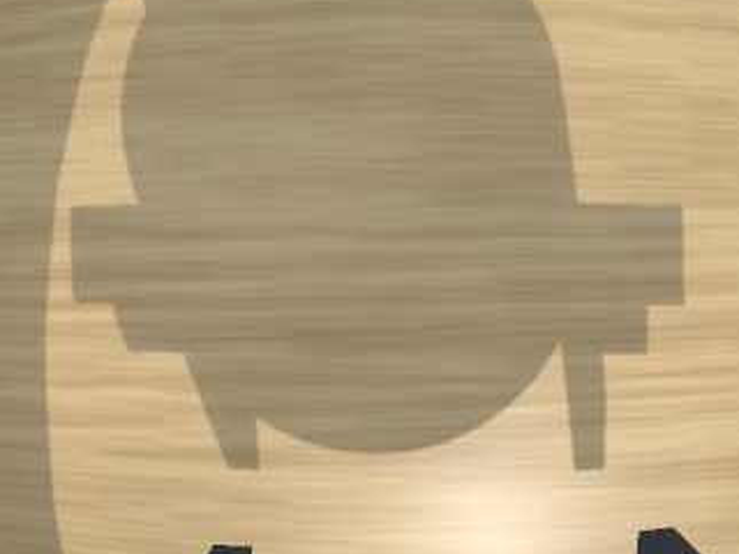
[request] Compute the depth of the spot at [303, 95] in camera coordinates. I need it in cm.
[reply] 16 cm.
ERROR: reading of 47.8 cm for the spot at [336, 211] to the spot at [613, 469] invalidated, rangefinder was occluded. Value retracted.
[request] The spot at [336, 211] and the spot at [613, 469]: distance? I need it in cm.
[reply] 8.6 cm.
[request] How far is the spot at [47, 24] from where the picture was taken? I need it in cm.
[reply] 16.3 cm.
